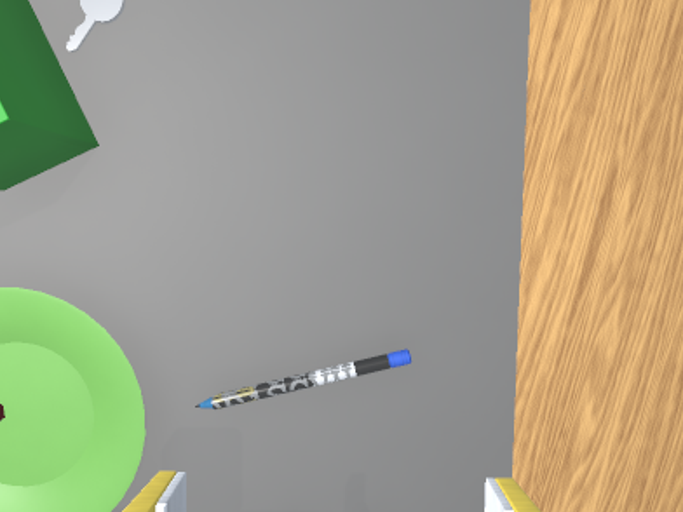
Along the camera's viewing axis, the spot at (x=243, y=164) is 31.2cm out.
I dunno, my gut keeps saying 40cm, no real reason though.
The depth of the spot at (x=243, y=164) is 31.2cm.
